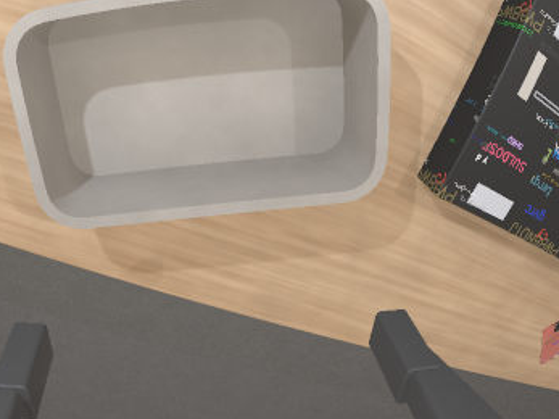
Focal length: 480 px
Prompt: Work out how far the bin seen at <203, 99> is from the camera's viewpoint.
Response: 24.4cm

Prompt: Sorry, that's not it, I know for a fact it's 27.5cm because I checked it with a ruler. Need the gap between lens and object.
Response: 27.5cm

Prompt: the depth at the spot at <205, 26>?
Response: 25.6cm

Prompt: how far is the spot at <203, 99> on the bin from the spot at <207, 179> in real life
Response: 4.8cm

